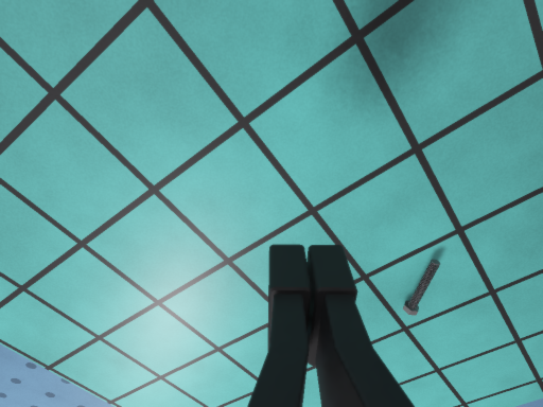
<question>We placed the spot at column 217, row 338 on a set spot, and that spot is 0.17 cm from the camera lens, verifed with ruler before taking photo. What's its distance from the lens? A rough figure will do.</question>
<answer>That 0.17 cm doesn't fit this picture. I'd estimate 0.17 m.</answer>
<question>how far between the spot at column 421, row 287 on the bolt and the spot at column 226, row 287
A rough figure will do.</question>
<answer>Roughly 0.09 m.</answer>
